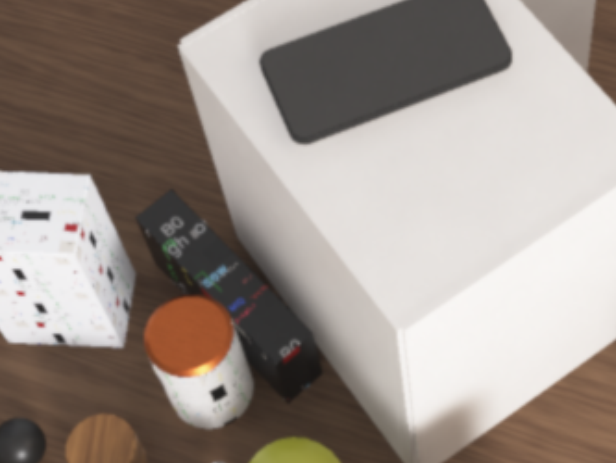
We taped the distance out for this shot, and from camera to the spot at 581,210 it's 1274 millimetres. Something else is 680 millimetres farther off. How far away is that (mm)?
1954
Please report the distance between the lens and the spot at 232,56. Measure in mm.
1374
